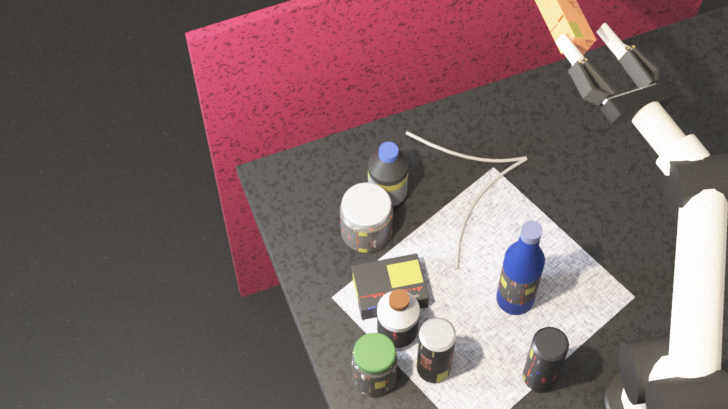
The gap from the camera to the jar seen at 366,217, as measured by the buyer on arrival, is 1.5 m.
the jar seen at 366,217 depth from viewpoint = 1.5 m.
